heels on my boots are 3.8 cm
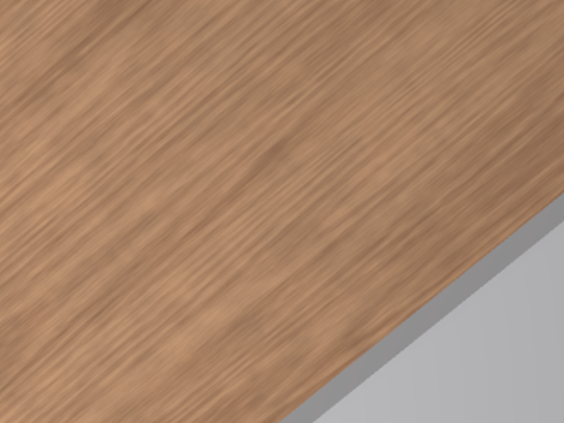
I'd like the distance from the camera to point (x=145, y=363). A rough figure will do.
The z-distance from the camera to point (x=145, y=363) is 96 cm.
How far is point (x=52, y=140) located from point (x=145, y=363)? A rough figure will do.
The vector from point (x=52, y=140) to point (x=145, y=363) has a length of 33 cm.
